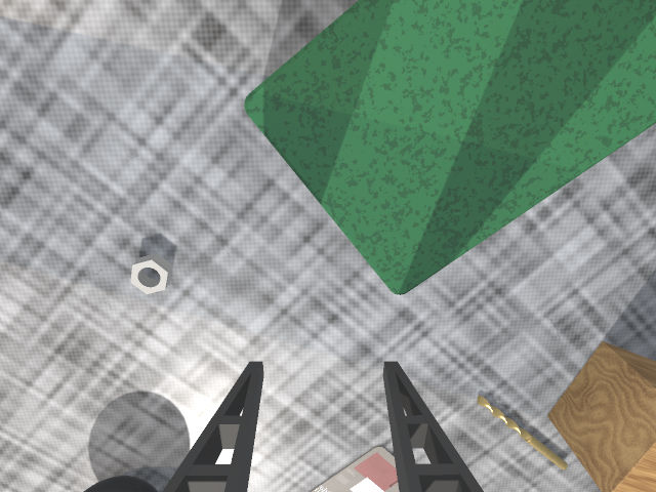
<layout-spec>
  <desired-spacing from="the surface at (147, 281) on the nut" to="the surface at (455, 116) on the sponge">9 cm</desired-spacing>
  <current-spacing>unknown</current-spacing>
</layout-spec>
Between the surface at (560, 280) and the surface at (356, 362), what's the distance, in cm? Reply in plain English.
That's roughly 9 cm.
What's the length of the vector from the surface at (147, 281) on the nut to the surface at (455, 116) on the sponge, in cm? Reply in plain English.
Just about 13 cm.
